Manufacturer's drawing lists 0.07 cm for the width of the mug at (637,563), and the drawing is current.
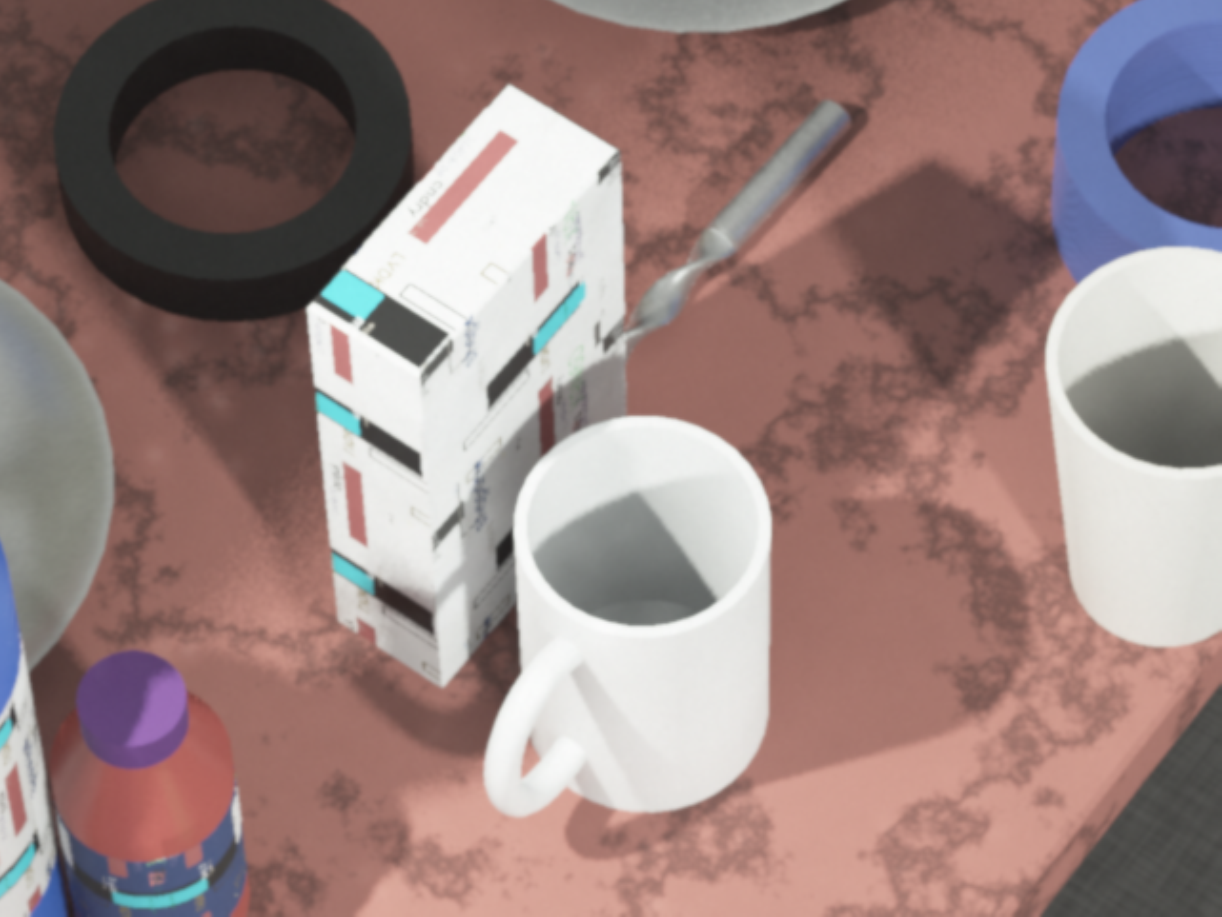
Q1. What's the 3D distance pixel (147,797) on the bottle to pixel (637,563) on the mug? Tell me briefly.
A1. ~0.19 m

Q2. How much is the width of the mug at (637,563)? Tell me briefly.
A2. That 0.07 cm doesn't fit this picture. I'd estimate 0.07 m.

